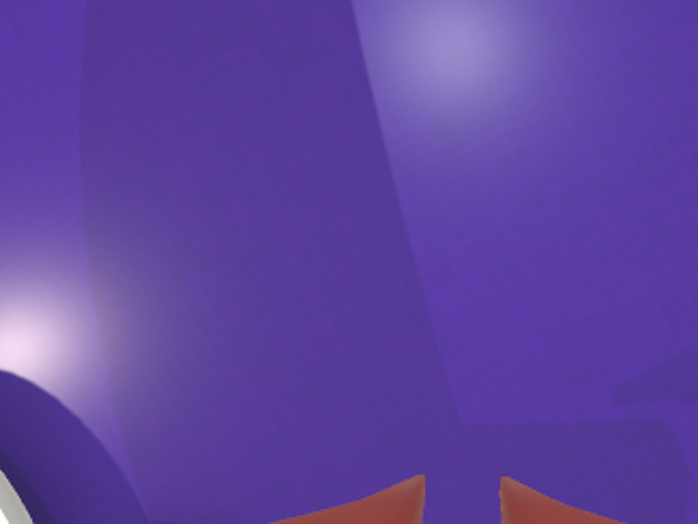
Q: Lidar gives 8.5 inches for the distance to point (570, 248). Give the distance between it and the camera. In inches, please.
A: 8.5 inches
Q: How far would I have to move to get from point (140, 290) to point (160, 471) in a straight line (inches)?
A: 3.2 inches
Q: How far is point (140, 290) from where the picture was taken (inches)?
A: 10 inches
